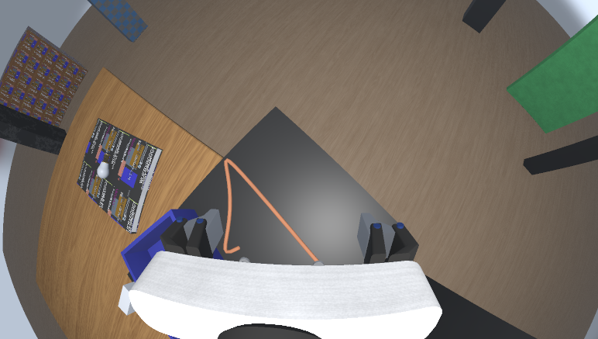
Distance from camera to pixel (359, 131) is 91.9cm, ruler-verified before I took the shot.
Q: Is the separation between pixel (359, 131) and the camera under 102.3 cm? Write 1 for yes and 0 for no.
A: 1
